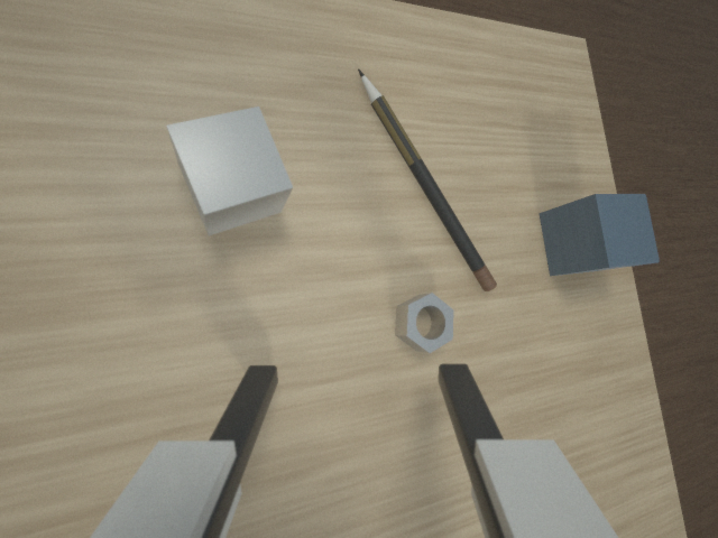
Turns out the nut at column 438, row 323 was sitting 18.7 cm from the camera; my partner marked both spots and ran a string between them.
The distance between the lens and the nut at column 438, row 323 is 18.7 cm.
